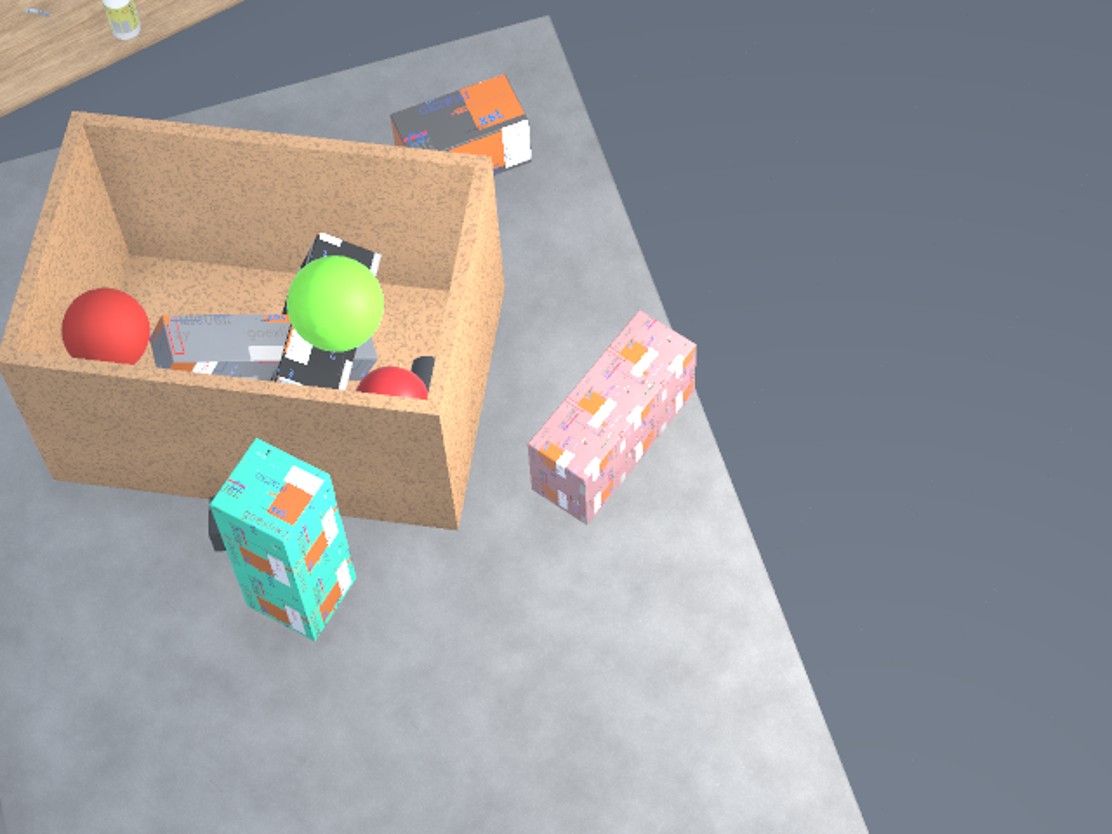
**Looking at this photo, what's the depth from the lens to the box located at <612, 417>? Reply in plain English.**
I'd say 2.09 m.

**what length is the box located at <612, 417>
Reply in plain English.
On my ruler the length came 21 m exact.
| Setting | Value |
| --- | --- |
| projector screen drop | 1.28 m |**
About 0.19 m, going by the photo. Is 21 m a typo?

